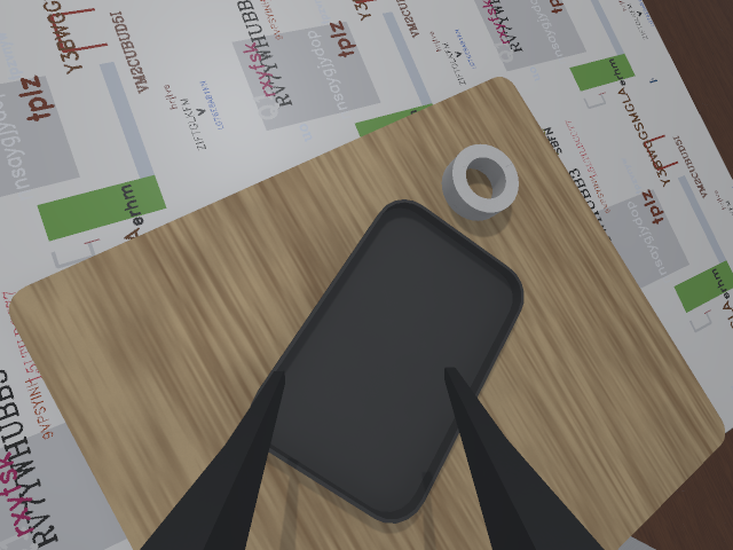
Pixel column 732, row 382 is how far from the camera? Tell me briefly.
It's about 32.9 centimetres away.
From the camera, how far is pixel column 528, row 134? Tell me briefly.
About 32.6 centimetres.
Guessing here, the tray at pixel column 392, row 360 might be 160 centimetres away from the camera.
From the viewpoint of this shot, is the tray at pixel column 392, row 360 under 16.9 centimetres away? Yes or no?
no
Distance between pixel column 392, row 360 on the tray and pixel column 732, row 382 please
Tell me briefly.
Straight line: 29.7 centimetres.
